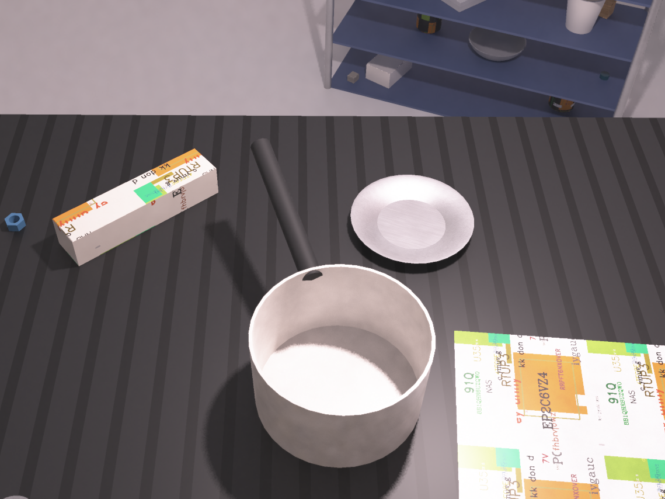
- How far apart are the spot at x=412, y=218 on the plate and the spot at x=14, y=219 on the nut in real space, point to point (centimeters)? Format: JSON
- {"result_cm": 45.9}
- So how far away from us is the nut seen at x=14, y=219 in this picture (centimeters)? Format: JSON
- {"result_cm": 101.1}
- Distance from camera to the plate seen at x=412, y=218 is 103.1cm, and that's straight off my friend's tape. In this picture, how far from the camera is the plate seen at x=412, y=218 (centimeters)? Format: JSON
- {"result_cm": 103.1}
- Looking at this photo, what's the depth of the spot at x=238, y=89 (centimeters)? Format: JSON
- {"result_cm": 232.6}
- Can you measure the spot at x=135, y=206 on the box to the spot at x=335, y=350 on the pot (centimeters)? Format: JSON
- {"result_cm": 27.9}
